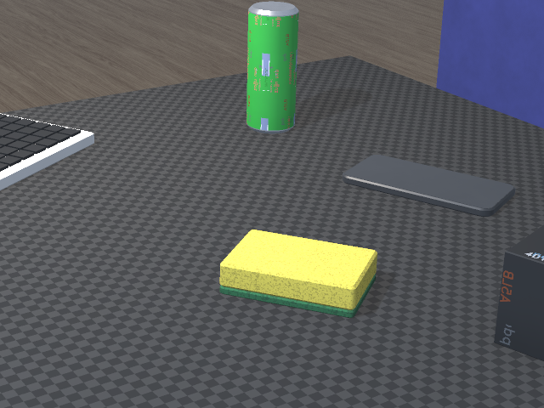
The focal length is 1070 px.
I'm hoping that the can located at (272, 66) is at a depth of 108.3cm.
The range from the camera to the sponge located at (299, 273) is 79.2cm.
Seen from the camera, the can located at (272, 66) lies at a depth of 112.1cm.
